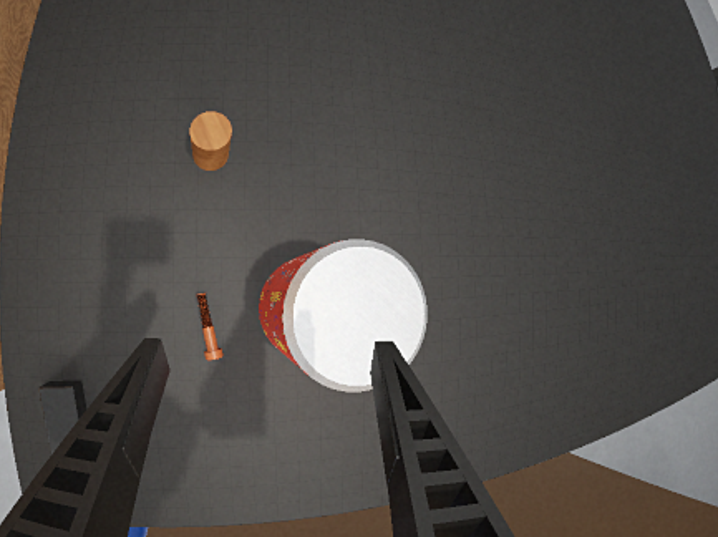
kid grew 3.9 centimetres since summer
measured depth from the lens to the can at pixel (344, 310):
19.3 centimetres
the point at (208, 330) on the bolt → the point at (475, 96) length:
31 centimetres
